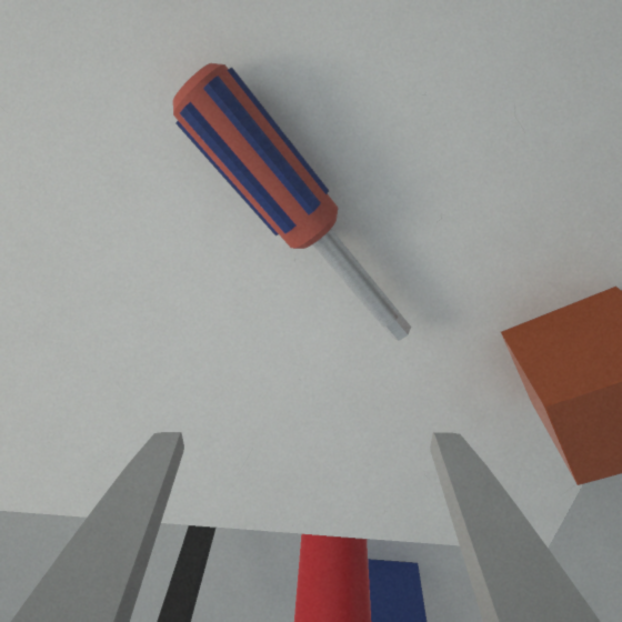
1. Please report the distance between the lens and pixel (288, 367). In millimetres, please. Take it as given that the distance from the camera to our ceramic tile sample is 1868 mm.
Close to 214 mm.
